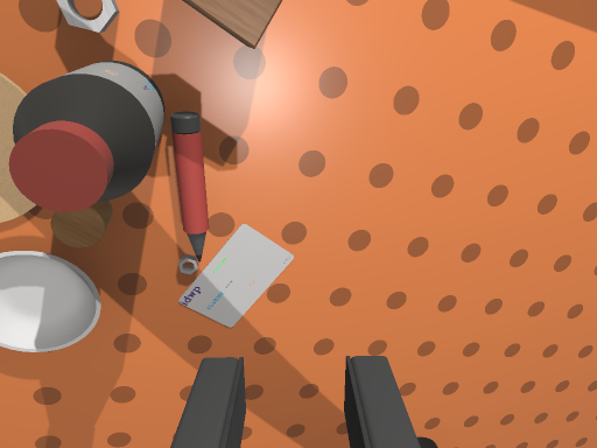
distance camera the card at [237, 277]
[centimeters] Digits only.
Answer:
31.9
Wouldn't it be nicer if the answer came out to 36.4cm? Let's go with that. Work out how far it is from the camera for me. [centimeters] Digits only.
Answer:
31.9
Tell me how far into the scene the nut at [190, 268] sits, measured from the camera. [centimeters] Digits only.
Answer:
30.2
